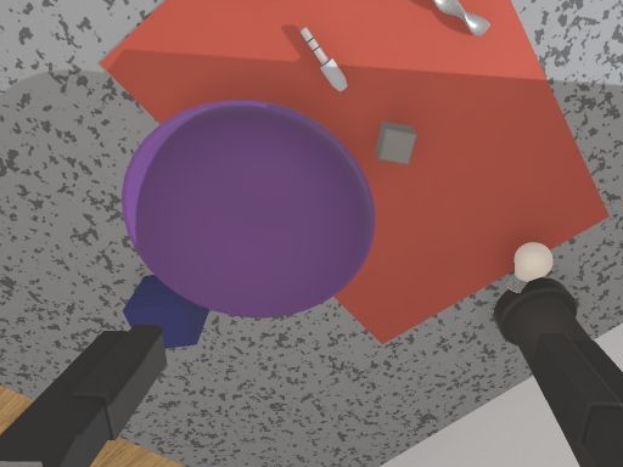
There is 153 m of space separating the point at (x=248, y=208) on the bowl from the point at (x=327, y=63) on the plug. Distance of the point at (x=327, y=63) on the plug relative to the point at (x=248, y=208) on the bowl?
Roughly 153 millimetres. The 153 m figure must have the wrong number or unit.
